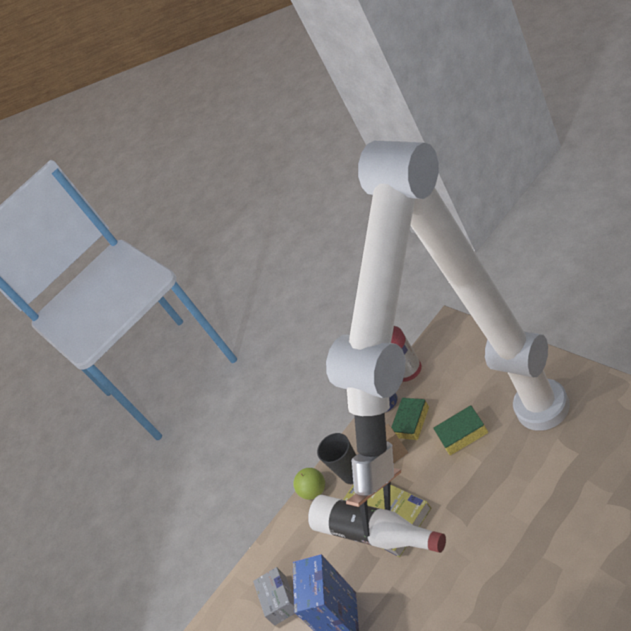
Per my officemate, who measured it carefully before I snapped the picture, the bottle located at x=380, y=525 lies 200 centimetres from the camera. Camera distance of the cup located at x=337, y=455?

Relative to the camera, the cup located at x=337, y=455 sits at a depth of 271 centimetres.

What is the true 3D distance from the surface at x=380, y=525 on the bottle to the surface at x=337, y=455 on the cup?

Taking depth into account, the surface at x=380, y=525 on the bottle and the surface at x=337, y=455 on the cup are 72 centimetres apart.

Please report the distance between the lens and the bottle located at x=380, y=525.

The scene depth at the bottle located at x=380, y=525 is 200 centimetres.

